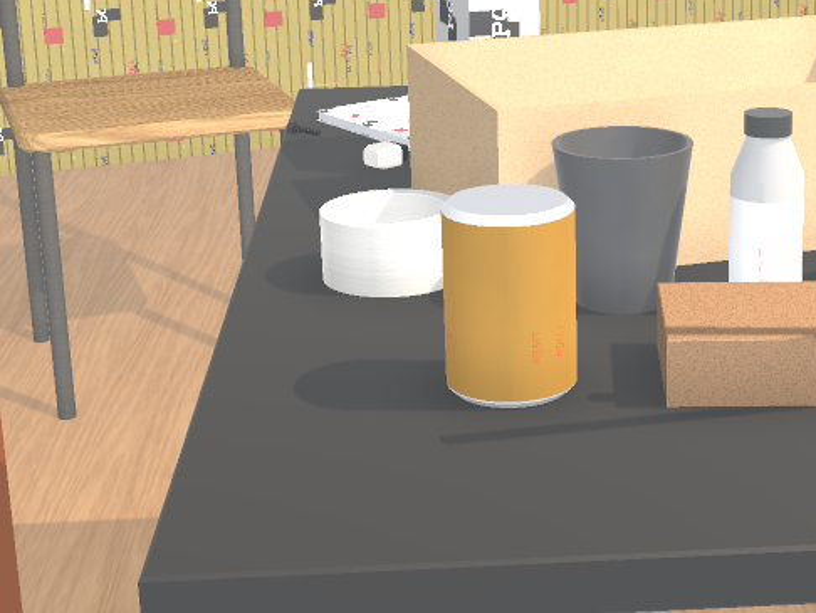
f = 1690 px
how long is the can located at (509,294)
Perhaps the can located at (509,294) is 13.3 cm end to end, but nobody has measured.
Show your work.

Depth ≈ 93.8 cm
Edges: (507, 183), (510, 407)
Size in the image = sqrt((510 - 507)^2 + (407 - 183)^2) = 224 px
True size = depth * size in the image / focal length = 93.8 * 224 / 1690 = 12.4 cm
